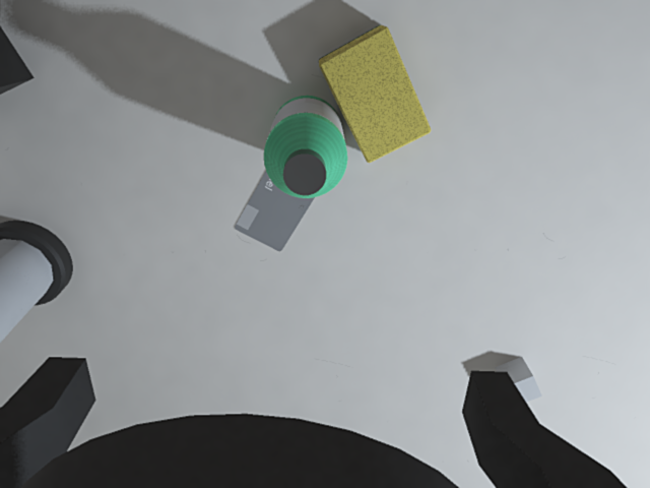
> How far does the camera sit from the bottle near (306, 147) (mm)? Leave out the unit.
345
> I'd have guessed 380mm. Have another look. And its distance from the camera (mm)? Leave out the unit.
345
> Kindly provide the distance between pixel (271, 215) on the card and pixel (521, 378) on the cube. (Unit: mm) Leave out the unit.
333
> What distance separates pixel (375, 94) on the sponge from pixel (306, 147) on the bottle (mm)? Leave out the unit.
101
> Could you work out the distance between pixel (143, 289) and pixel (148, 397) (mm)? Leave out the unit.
153
